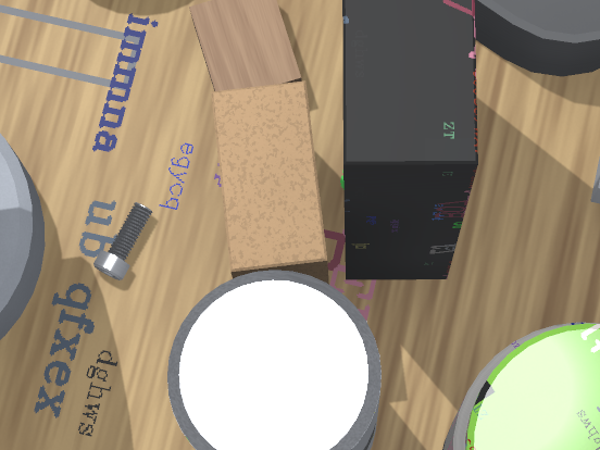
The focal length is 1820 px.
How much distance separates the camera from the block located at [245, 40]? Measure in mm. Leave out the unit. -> 687
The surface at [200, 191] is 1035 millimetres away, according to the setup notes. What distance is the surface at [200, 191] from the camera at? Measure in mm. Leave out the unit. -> 1035
